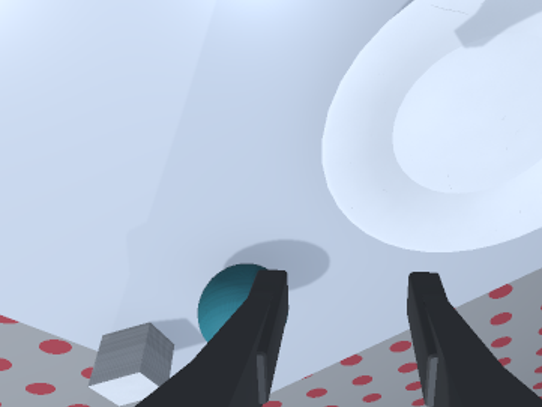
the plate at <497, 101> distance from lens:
8.3 in
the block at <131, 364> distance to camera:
13 in
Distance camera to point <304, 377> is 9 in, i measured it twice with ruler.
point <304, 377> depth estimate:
9 in
